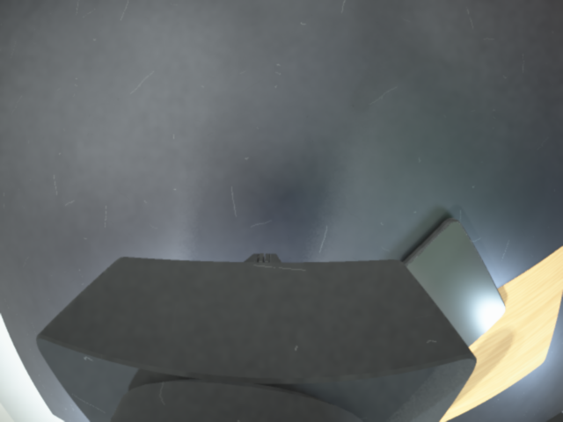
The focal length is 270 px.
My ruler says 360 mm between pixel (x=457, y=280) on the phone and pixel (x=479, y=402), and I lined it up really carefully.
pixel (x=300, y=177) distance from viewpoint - 263 mm.
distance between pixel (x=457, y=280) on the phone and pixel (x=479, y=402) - 360 mm.
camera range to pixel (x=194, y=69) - 243 mm.
